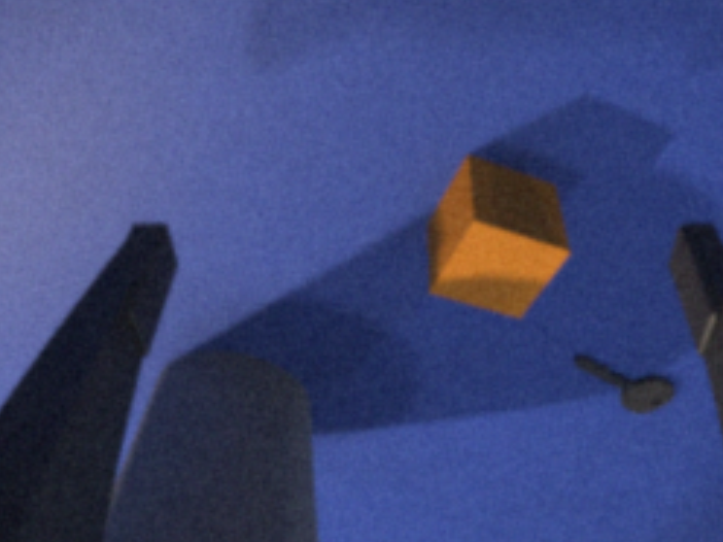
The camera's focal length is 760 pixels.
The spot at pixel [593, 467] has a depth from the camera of 33.3 centimetres.
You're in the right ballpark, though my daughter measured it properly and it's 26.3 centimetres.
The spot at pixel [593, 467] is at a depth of 26.3 centimetres.
